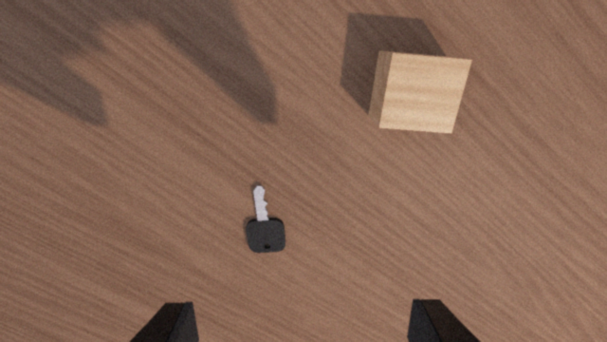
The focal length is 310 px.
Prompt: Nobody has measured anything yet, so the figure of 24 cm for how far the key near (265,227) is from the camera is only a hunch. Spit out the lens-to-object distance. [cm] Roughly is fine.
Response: Maybe 18 cm.

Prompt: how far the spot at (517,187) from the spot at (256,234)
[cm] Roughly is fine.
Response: It comes to 16 cm.

